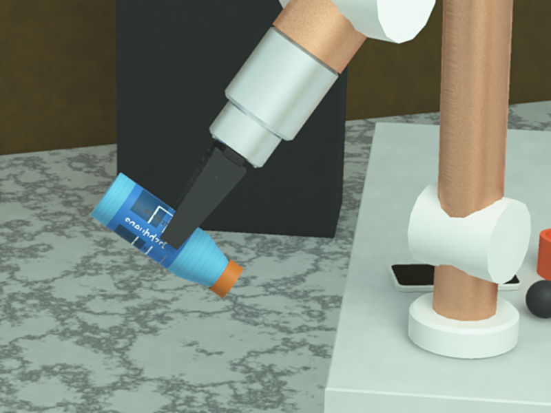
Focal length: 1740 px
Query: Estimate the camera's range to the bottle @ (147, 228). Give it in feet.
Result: It's about 4.6 feet away.
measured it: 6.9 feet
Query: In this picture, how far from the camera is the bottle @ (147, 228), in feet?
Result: 6.9 feet.
